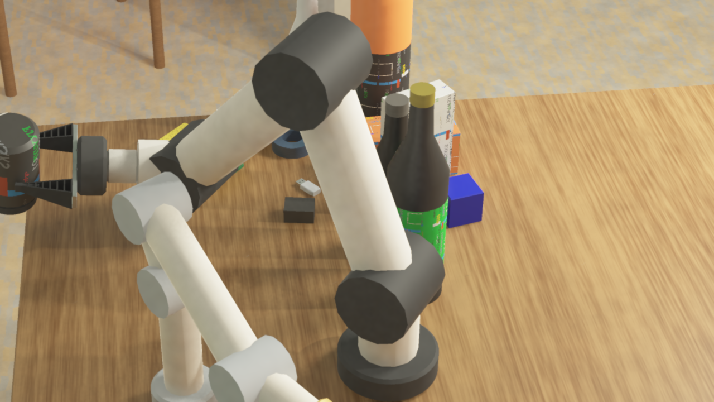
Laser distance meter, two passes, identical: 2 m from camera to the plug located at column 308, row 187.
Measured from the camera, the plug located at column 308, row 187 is 2 m away.
